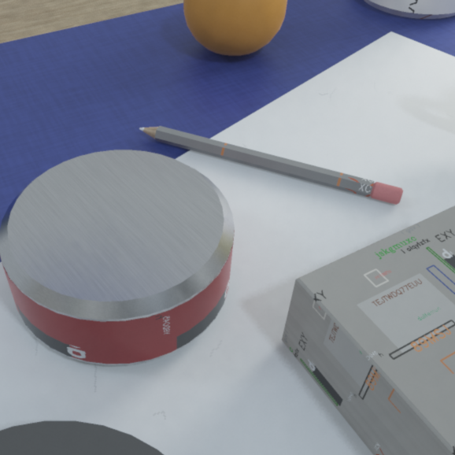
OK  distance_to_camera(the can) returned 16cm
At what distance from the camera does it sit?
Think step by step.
Depth ~ 16.0 cm (as stated)
So the depth is 16.0 cm.
